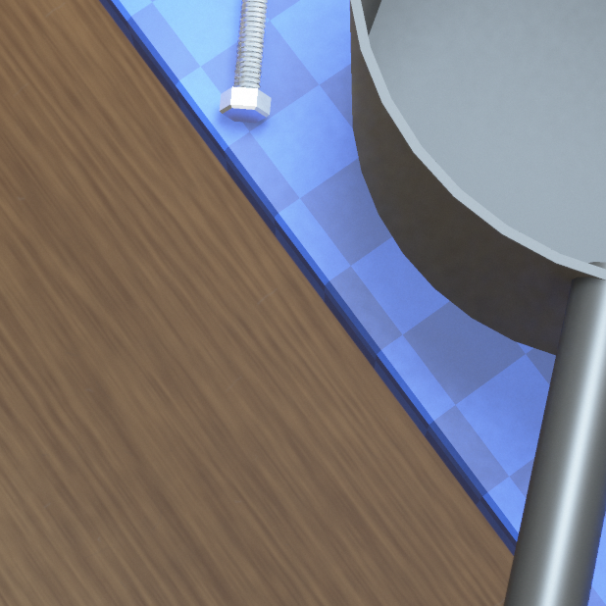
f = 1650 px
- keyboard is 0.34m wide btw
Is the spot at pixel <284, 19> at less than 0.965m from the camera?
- yes
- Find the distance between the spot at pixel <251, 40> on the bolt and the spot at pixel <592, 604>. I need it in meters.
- 0.231m
